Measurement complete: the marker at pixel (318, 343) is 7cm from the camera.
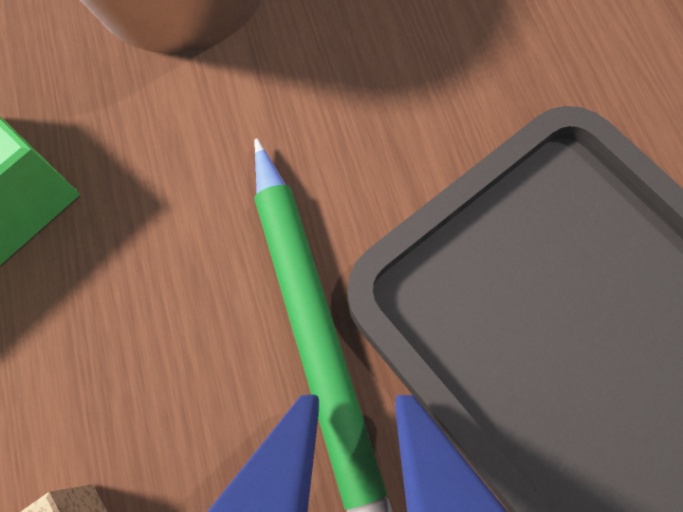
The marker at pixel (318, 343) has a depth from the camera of 7cm.
